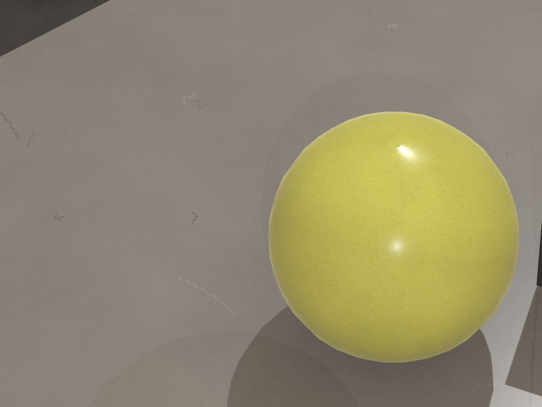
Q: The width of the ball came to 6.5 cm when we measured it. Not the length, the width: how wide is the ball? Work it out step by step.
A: Physical size = 6.5 cm, as given
Answer: 6.5 cm
